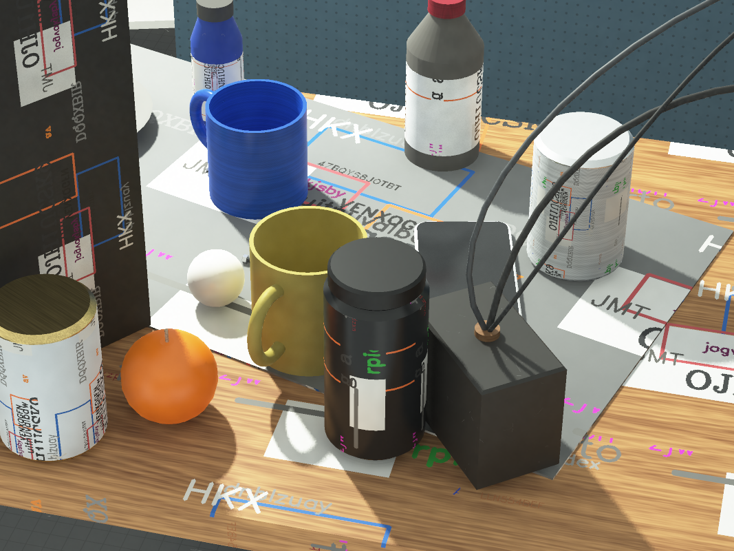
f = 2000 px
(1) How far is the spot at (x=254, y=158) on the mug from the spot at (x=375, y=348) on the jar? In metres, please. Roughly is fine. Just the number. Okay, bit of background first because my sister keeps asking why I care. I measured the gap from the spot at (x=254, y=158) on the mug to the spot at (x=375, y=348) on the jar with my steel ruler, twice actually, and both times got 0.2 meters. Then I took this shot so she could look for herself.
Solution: 0.2
